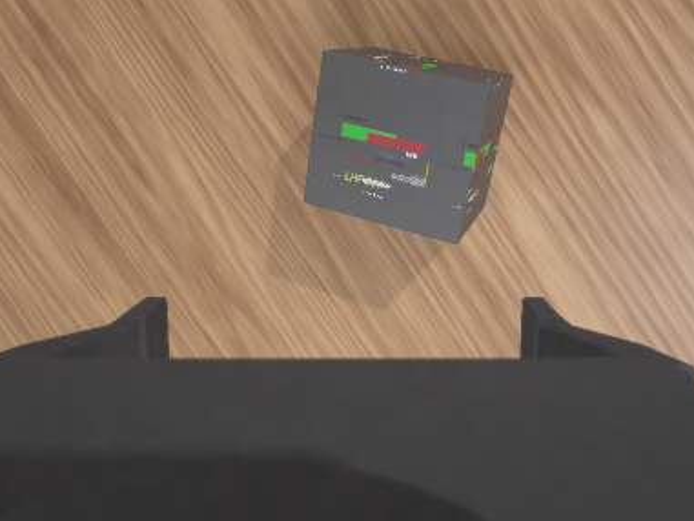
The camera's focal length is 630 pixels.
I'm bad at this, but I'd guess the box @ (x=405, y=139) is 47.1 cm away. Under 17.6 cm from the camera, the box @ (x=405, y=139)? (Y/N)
N
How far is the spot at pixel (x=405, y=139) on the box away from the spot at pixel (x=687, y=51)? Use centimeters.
13.1 cm
